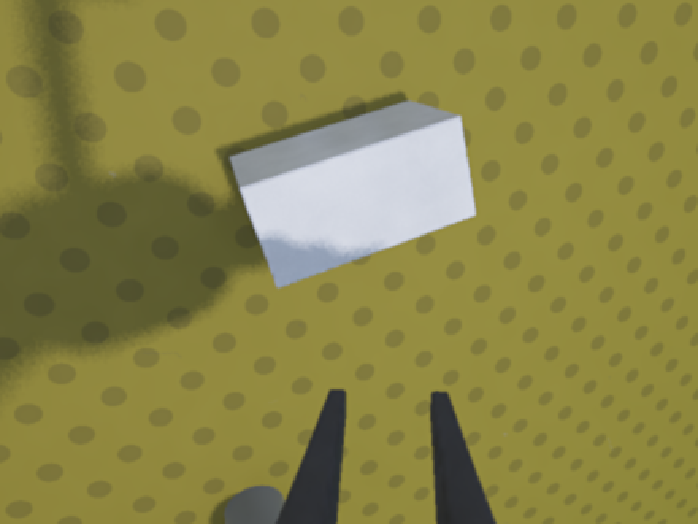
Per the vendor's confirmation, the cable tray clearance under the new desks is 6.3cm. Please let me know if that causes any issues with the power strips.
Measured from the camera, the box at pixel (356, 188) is 21cm away.
